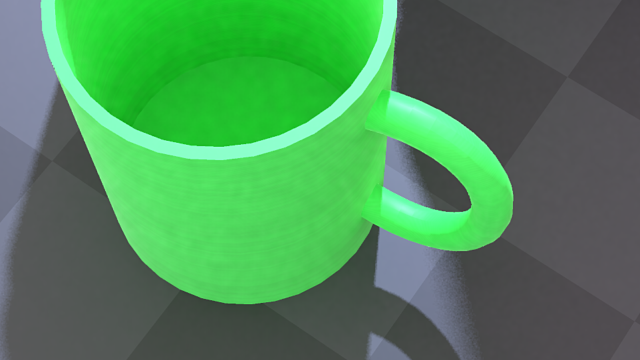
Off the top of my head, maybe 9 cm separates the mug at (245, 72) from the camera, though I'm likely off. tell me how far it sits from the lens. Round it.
40 cm
